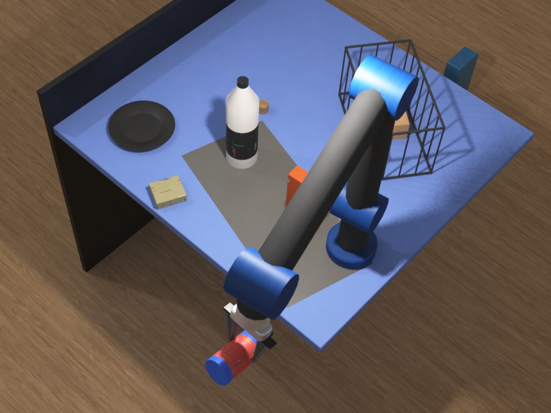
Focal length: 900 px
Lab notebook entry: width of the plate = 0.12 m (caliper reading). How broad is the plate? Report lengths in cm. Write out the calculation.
True size = 12.0 cm (given)
There's nothing to calculate: the width is 12.0 cm.
